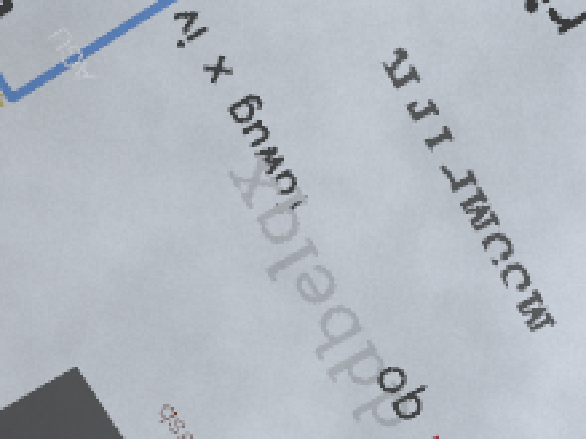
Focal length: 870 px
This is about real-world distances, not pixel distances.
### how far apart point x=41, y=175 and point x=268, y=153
5.3 cm

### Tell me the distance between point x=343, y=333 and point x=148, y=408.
Around 5.2 cm.

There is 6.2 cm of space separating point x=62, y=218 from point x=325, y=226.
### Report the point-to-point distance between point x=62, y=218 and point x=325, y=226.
Straight line: 6.2 cm.

